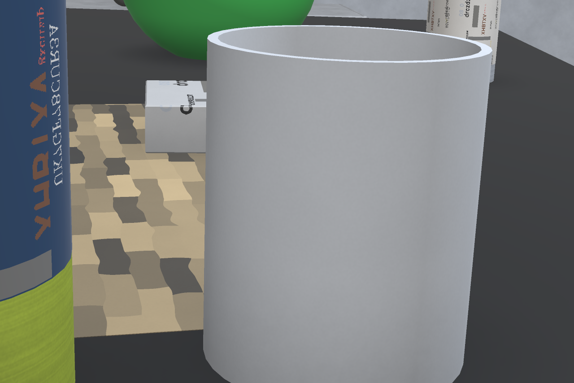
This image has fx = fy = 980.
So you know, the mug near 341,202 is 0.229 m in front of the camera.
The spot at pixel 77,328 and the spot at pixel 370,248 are 0.1 m apart.
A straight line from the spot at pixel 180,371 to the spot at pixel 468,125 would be 0.1 m long.
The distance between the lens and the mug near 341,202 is 0.229 m.
